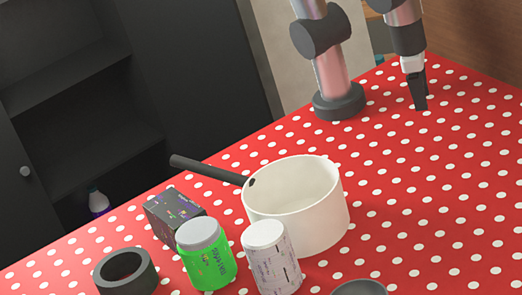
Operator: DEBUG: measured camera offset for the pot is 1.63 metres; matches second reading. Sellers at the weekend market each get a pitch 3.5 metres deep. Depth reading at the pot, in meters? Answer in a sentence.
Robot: It's 1.63 metres.
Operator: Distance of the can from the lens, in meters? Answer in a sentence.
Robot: That's 1.39 metres.
